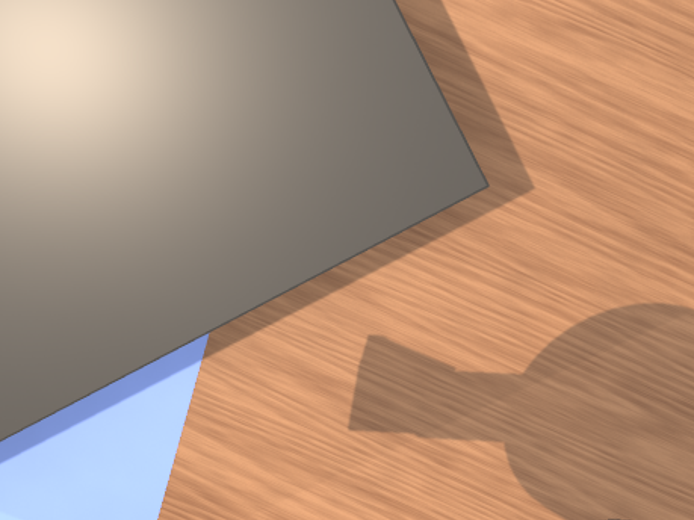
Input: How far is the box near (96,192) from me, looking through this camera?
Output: 20.5 centimeters
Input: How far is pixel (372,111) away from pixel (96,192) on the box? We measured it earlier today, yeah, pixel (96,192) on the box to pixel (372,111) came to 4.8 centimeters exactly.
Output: 4.8 centimeters
